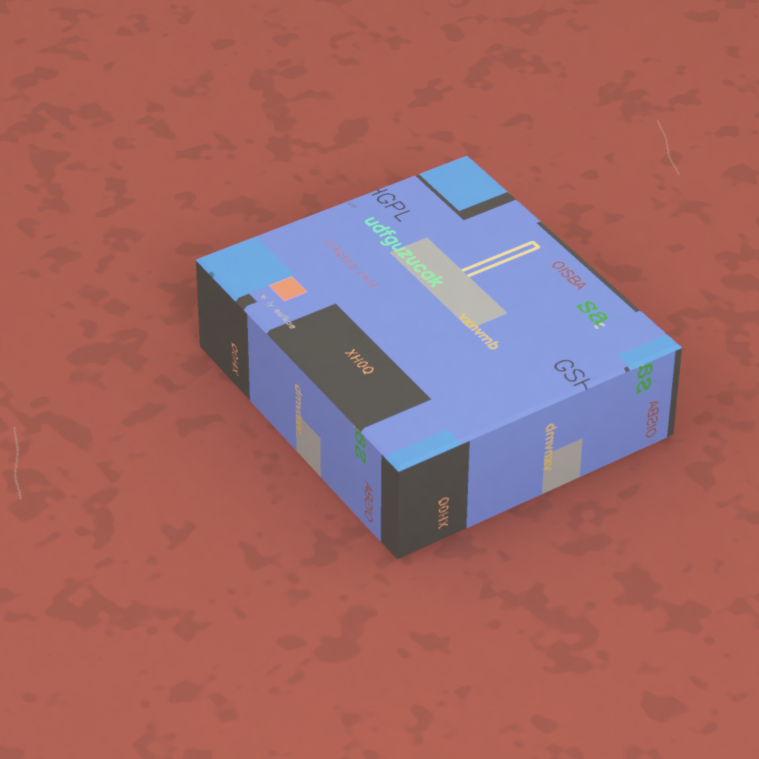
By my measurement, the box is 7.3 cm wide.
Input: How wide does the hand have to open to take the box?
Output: 7.3 cm
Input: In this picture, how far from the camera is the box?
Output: Roughly 55.6 cm
